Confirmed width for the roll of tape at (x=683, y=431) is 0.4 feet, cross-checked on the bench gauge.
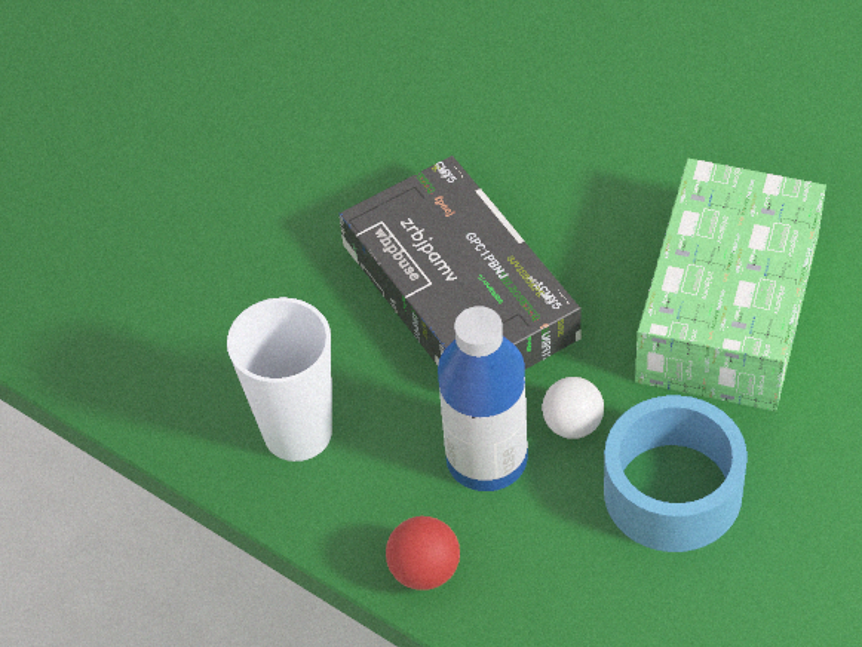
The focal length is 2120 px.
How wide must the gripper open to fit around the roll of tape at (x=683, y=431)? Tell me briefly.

It's 0.4 feet.

